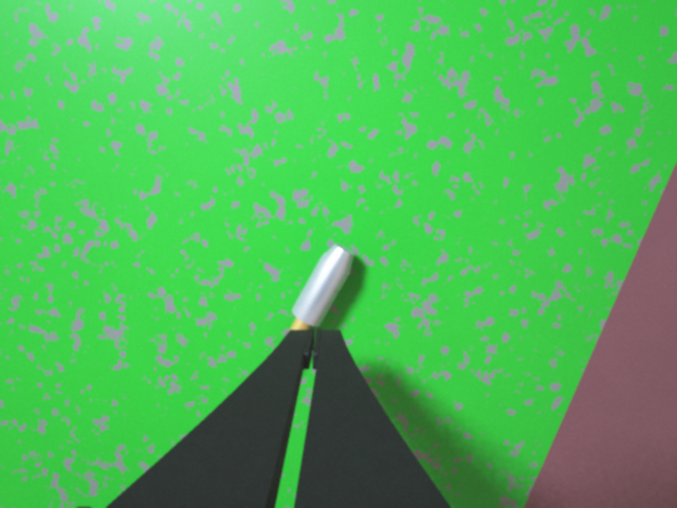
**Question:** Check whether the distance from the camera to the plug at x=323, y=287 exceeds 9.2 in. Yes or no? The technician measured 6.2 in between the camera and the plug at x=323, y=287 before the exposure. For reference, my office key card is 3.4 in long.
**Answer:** No

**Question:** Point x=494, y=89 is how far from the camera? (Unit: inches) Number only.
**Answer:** 6

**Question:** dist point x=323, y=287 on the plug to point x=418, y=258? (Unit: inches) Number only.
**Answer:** 1.5

